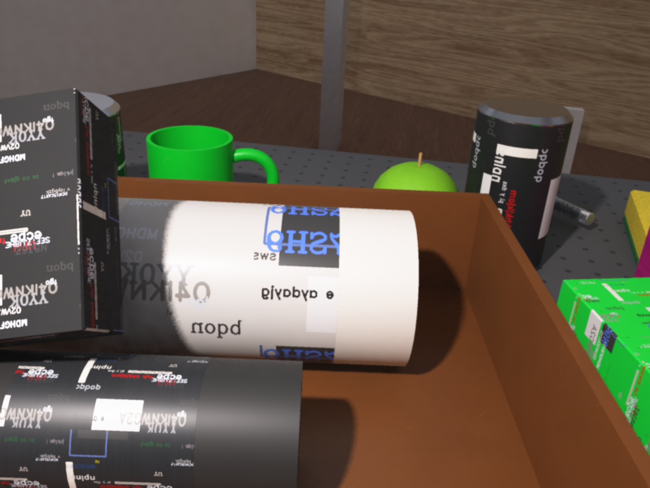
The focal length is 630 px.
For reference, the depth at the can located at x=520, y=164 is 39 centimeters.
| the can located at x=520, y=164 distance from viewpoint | 39 centimeters |
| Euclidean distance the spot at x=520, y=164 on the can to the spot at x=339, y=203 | 11.7 centimeters |
